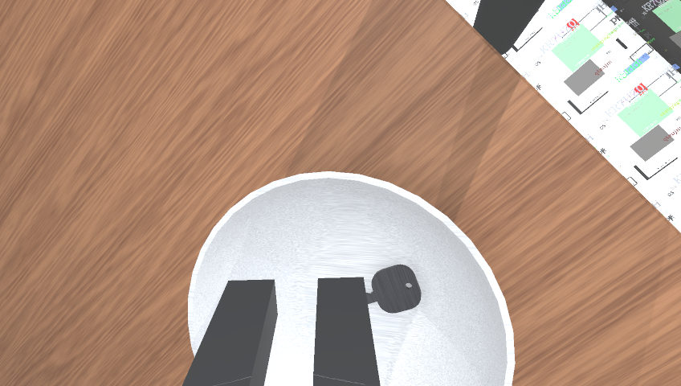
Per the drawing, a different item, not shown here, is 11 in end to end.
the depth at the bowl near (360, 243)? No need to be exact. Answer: 9 in
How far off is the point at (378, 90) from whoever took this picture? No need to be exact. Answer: 8 in
